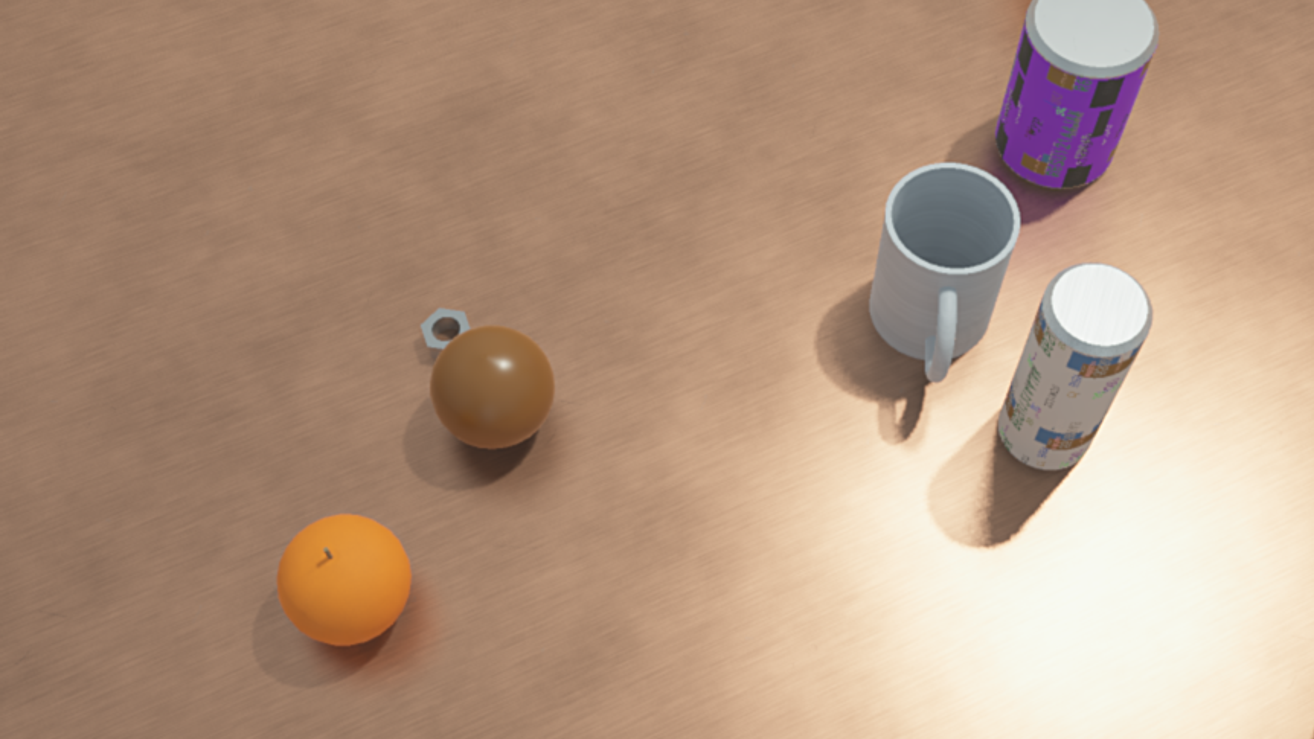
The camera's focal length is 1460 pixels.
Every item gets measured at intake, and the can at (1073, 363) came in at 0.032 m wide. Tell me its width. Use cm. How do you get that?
Real span = 3.2 cm (your figure)
Answer: 3.2 cm
